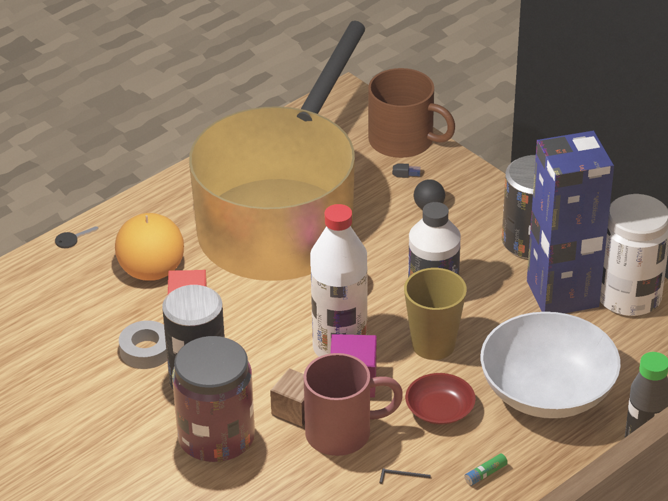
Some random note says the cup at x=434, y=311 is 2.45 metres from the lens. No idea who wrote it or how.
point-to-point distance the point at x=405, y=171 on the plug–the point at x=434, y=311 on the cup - 0.35 metres
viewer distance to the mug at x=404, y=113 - 2.49 metres
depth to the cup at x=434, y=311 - 2.19 metres
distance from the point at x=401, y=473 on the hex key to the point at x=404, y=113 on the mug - 0.56 metres
